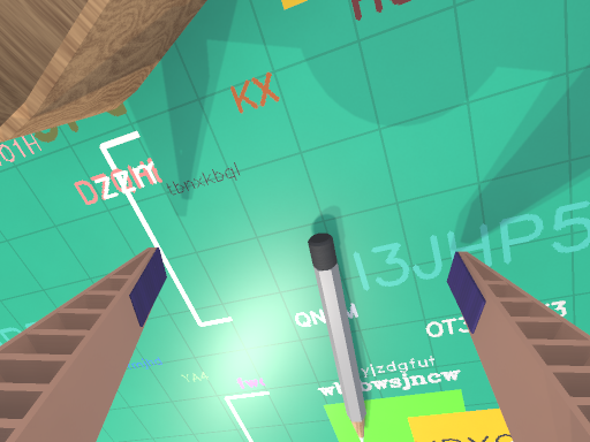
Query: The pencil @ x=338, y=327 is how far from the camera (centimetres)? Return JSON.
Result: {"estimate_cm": 15.8}
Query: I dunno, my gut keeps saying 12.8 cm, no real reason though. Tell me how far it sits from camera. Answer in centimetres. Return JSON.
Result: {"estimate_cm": 15.8}
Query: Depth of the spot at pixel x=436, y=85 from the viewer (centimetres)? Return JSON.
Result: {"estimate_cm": 11.9}
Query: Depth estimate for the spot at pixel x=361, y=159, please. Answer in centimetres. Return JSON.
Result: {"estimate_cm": 13.3}
